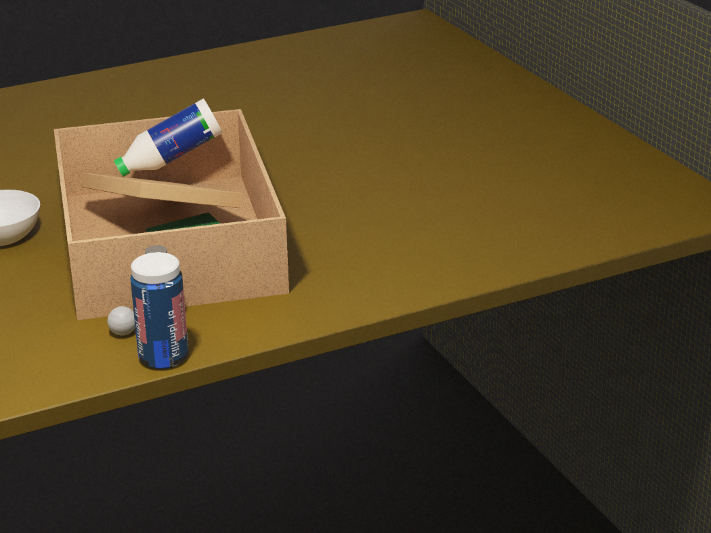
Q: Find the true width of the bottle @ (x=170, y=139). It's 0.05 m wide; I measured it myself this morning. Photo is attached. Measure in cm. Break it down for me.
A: Physical size ~ 5.0 cm, as given
There's nothing to calculate: the width is 5.0 cm.
